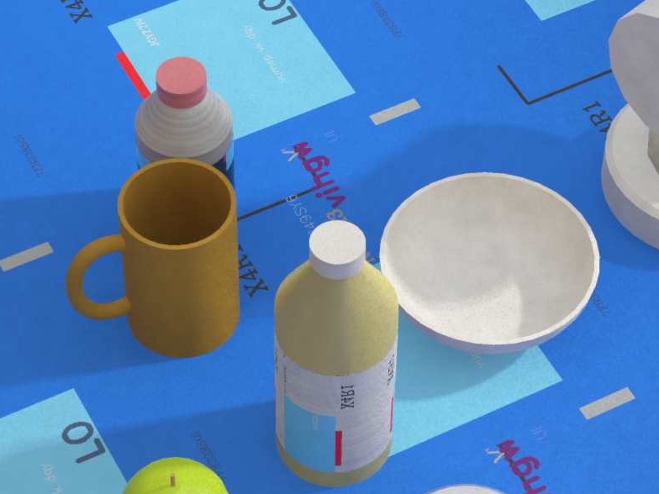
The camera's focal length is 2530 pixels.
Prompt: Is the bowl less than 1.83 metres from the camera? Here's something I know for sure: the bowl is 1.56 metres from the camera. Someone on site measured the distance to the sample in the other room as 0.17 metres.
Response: yes

